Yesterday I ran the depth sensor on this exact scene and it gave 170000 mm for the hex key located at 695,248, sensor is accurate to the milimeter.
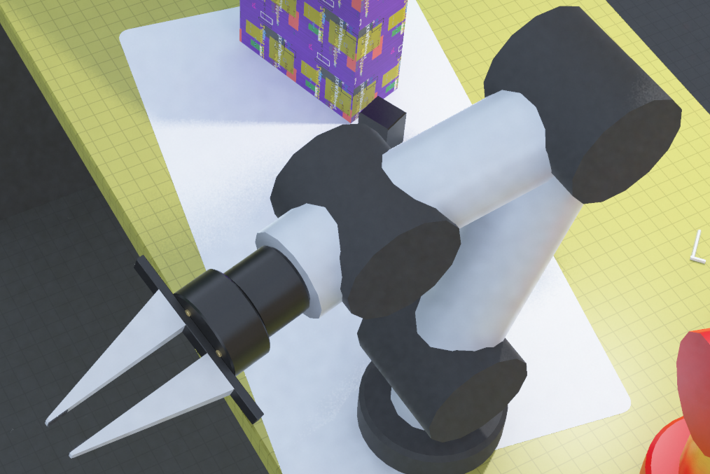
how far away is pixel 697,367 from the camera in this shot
roughly 1175 mm
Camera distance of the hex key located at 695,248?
About 1471 mm, going by the photo. Is 170000 mm a typo?
